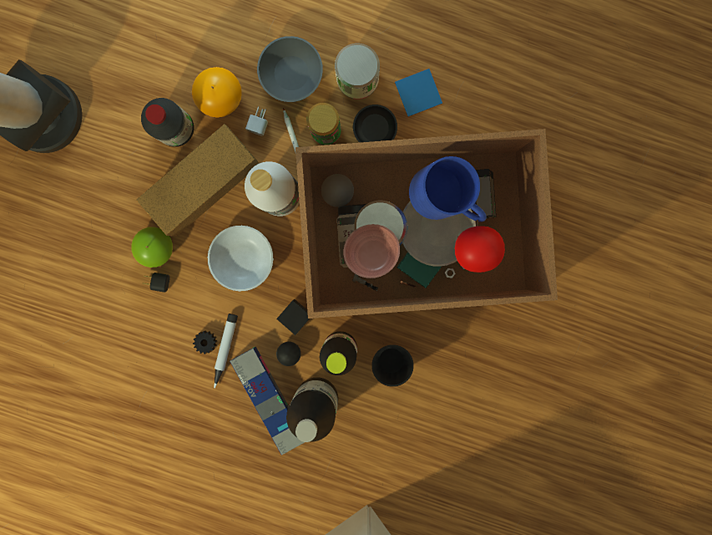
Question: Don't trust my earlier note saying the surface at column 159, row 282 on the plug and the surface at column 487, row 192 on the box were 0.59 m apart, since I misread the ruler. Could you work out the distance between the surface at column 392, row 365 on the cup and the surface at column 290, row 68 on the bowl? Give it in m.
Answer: 0.55

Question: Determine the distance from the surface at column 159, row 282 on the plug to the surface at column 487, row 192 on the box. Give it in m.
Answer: 0.58

